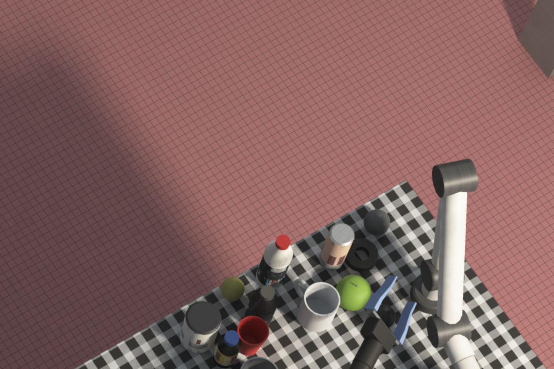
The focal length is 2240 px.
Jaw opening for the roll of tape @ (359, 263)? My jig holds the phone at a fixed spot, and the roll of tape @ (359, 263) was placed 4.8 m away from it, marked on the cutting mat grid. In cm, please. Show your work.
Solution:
Depth = 480.0 cm (given)
Opposite edges: (349, 249), (376, 262)
Size in the image = √((376 - 349)² + (262 - 249)²) = 30 px
Physical size = depth × size in the image / focal length = 480.0 × 30 / 2240 = 6.4 cm
